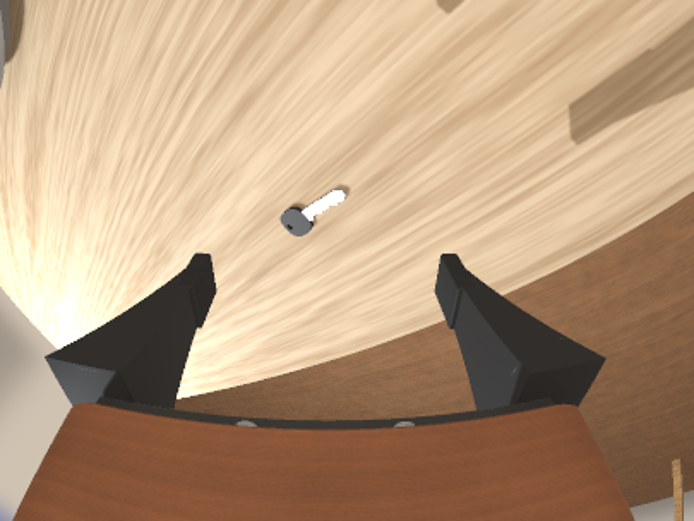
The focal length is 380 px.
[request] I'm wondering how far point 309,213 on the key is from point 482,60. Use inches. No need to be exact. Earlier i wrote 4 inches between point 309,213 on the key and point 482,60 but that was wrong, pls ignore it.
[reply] Approximately 5 inches.
